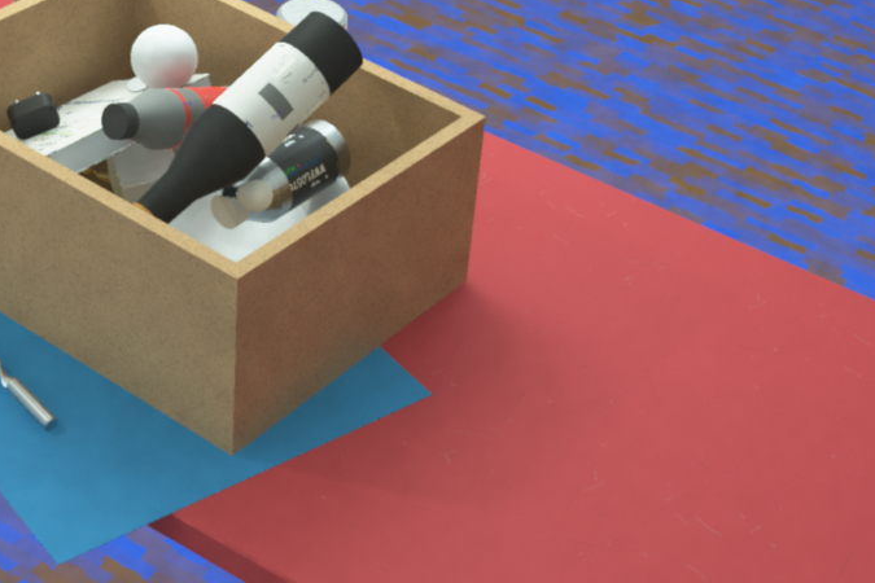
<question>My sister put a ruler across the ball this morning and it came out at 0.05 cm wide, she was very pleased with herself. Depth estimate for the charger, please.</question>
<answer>1.56 m</answer>
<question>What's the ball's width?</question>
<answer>About 0.05 m, going by the photo. Is 0.05 cm a typo?</answer>
